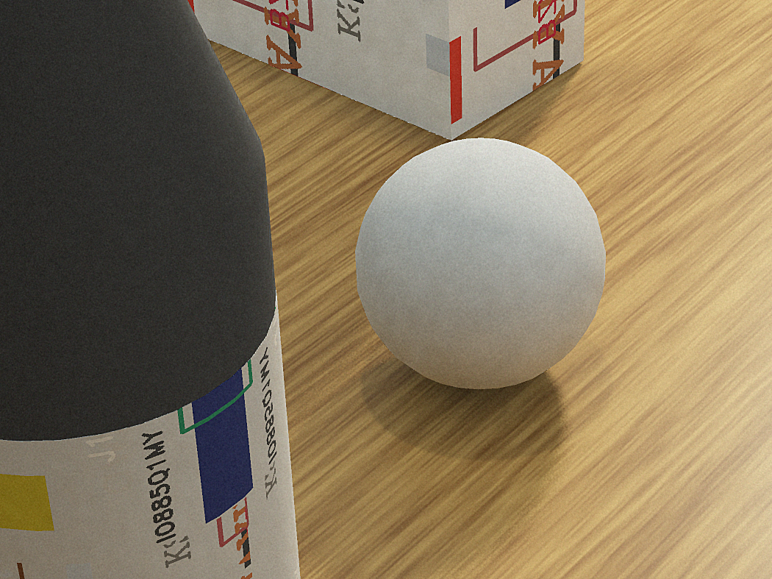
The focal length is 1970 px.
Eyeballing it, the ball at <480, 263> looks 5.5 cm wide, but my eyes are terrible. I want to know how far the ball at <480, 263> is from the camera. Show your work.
True span ≈ 5.5 cm
Opposite edges: (356, 263), (605, 263)
Apparent span = 605 - 356 = 249 px
Distance from the camera = focal length · true span / apparent span = 1970 · 5.5 / 249 = 43.5 cm
